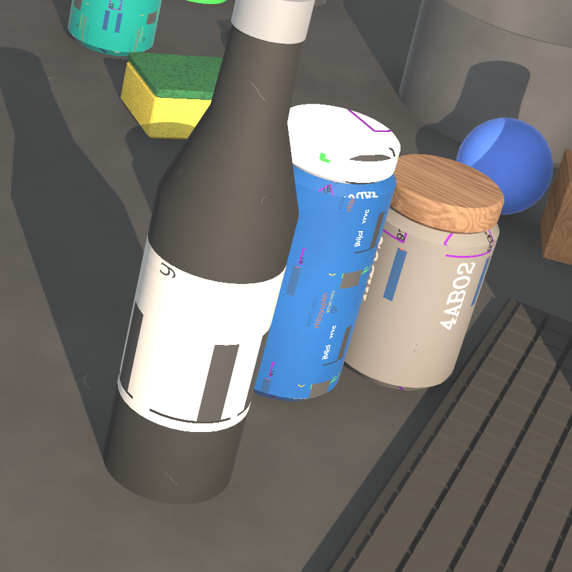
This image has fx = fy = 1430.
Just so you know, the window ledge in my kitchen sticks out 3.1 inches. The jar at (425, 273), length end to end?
4.9 inches
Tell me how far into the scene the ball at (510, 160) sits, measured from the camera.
37.5 inches
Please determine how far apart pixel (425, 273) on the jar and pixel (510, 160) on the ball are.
10 inches
